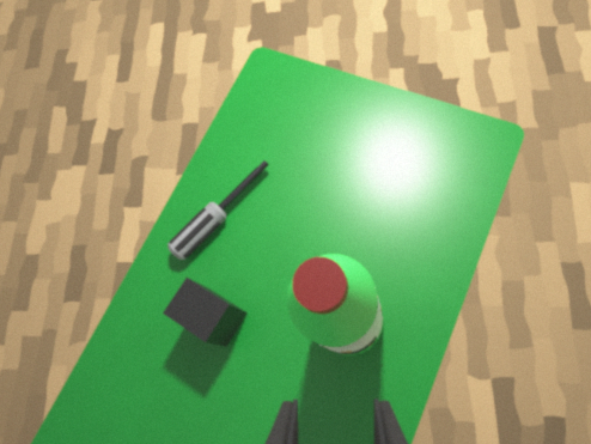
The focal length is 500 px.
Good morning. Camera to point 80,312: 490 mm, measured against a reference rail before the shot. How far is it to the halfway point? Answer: That would be 245 mm.
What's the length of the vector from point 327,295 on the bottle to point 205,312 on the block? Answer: I get 167 mm.
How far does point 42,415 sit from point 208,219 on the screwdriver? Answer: Straight line: 227 mm.
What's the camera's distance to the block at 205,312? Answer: 410 mm.
